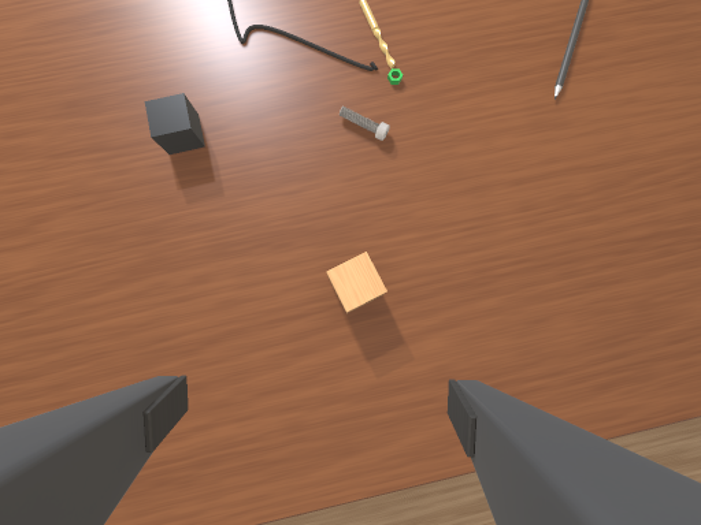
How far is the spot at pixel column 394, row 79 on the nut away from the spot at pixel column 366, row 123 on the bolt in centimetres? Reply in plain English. Around 5.7 cm.
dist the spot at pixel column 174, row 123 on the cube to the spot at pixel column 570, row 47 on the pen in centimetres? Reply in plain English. It's about 39.2 cm.
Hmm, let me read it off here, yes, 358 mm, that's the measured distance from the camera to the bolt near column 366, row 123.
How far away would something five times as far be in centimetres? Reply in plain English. Going by the figure you gave, it's 179 cm.
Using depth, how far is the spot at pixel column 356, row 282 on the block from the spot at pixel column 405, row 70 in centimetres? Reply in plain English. 22.4 cm
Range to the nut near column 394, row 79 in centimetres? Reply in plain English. The camera is 37 cm from the nut near column 394, row 79.
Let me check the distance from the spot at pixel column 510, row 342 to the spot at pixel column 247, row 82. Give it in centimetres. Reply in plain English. It comes to 34.7 cm.
